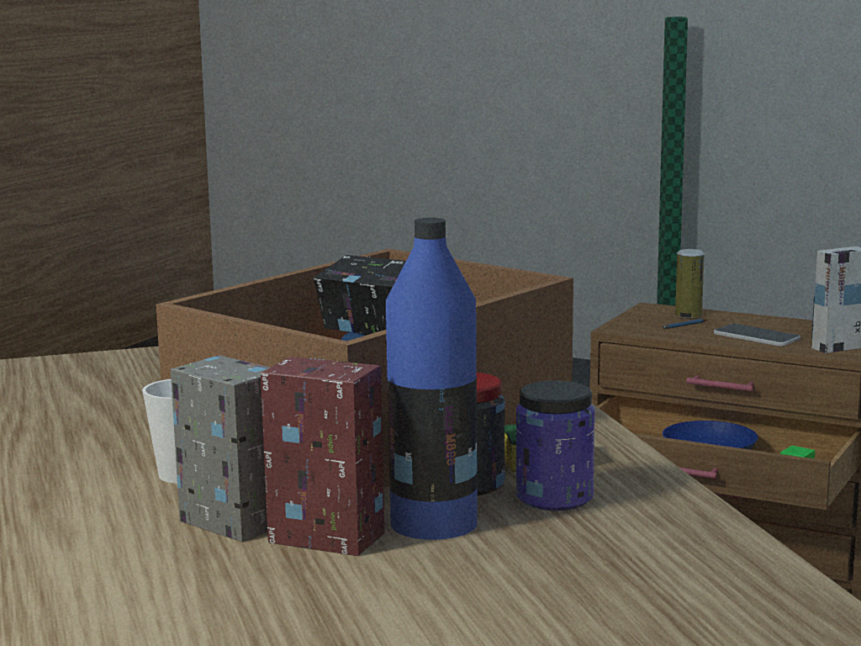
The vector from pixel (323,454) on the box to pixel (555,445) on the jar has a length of 0.25m.
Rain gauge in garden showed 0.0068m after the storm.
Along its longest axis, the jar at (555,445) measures 0.13m.
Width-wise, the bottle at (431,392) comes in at 0.09m.
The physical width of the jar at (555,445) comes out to 0.08m.
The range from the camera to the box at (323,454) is 1.5m.
